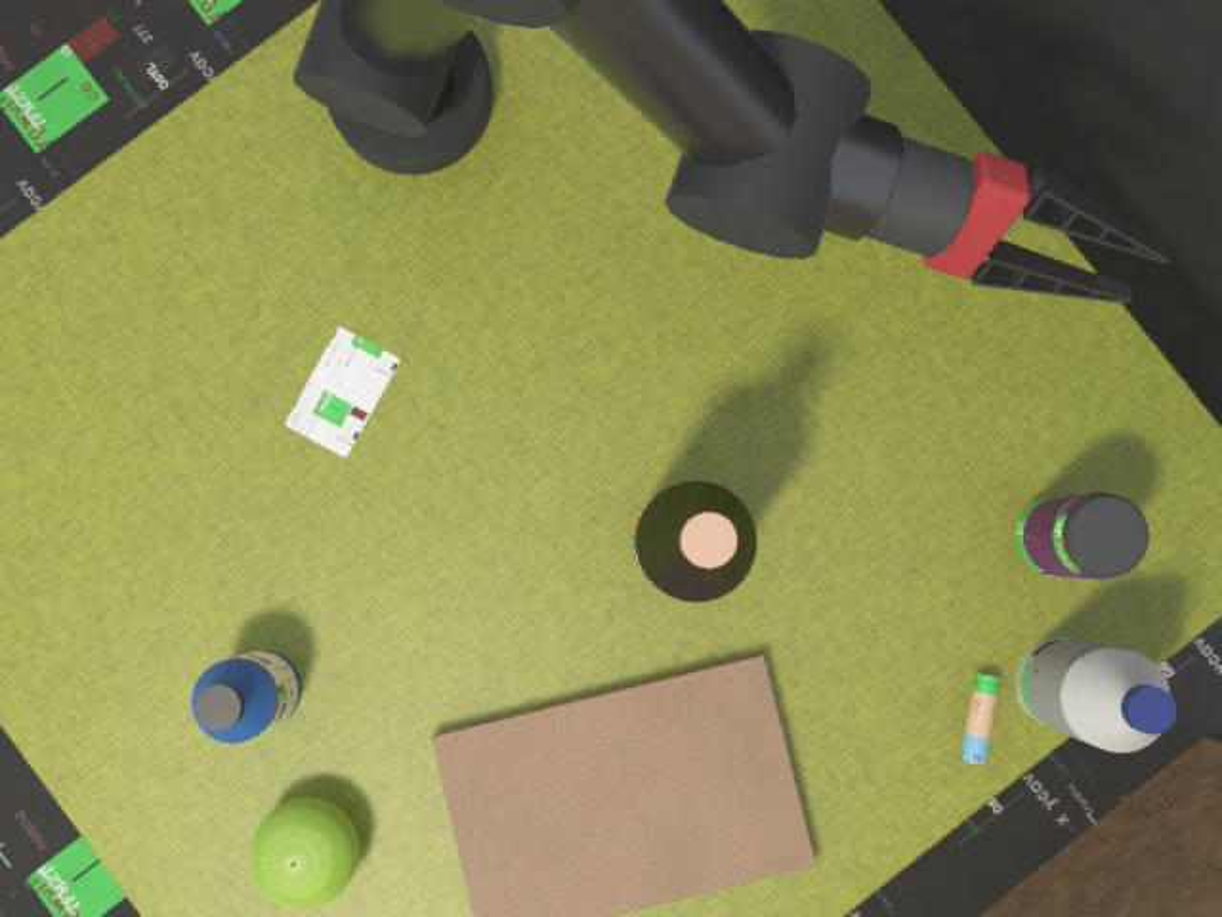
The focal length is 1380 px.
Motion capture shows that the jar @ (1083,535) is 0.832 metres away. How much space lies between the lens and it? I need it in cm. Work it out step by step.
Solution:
Distance from the camera = 83.2 cm (given)
There's nothing to calculate: the depth is 83.2 cm.
